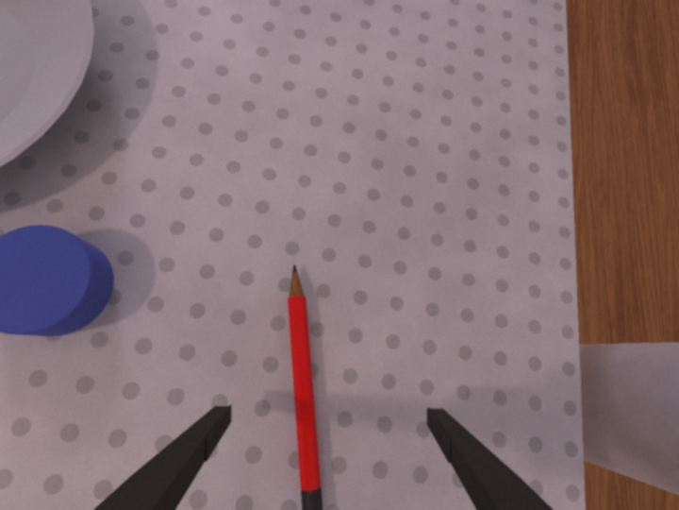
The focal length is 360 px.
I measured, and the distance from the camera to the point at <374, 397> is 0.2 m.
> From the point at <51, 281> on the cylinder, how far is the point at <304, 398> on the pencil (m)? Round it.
It comes to 0.13 m.
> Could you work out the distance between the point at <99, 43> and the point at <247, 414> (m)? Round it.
0.25 m
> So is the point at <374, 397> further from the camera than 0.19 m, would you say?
Yes.
